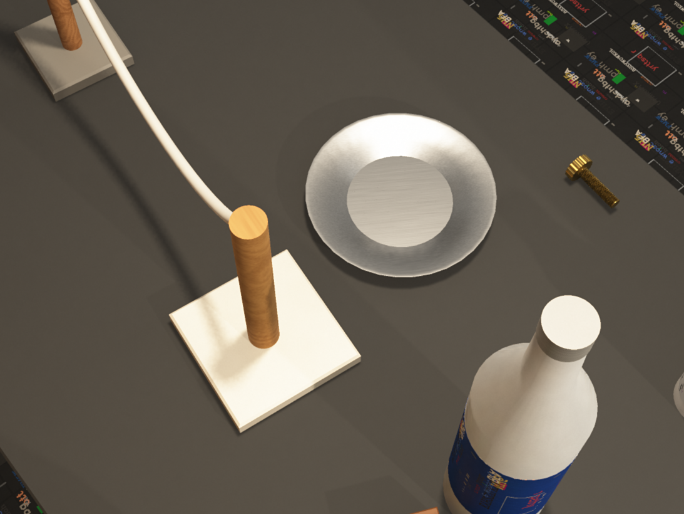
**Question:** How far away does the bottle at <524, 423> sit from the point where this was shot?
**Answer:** Roughly 24.5 in.

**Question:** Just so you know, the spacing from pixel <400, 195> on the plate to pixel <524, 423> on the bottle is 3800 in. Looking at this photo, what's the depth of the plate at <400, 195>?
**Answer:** Roughly 36.9 in.

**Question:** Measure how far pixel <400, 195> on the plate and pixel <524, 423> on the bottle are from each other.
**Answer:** I think there's been a mix-up: it looks like 13.8 in, not 3800 in.

